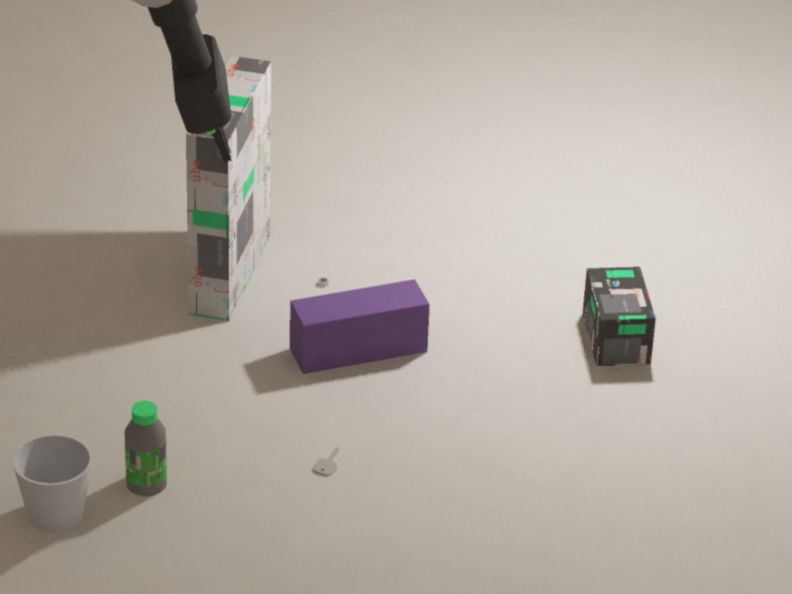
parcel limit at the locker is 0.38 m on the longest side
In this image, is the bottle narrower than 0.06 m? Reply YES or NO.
YES
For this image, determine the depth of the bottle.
3.04 m
